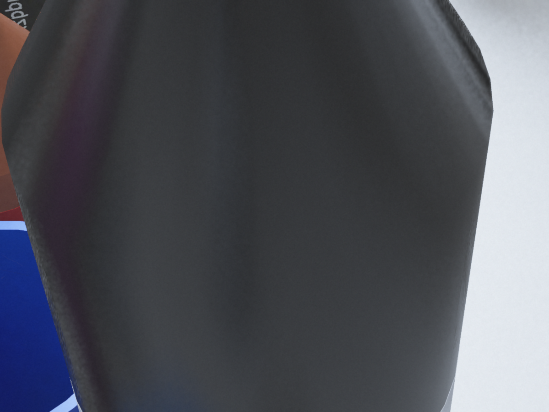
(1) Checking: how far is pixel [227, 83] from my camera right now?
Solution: 19.8 cm
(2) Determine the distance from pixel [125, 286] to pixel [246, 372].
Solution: 2.8 cm
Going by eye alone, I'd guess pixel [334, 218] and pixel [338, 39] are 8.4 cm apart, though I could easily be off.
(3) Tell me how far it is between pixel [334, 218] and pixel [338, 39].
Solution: 2.8 cm
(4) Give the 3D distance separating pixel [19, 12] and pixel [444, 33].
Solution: 27.9 cm
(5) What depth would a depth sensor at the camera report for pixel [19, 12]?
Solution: 47.1 cm
